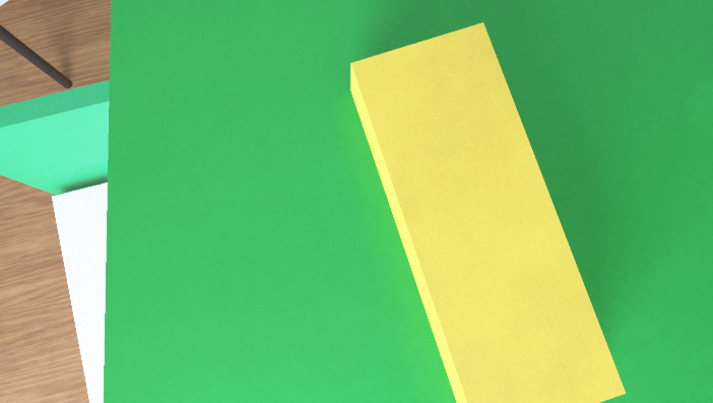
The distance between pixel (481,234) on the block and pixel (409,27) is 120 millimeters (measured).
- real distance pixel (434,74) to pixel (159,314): 171 millimeters
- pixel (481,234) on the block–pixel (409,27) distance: 120 millimeters
